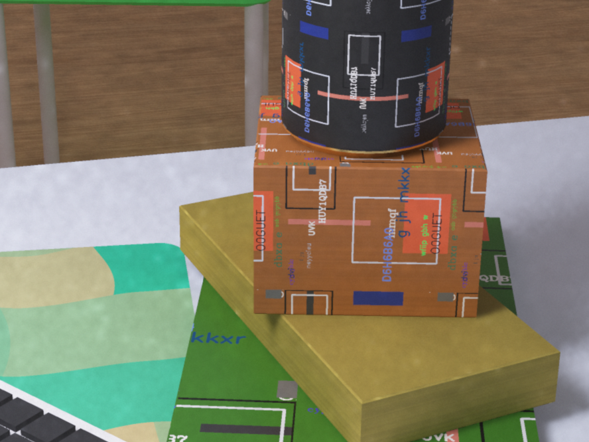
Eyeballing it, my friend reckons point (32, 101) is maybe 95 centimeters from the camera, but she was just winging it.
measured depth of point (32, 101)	290 centimeters
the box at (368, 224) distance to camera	62 centimeters
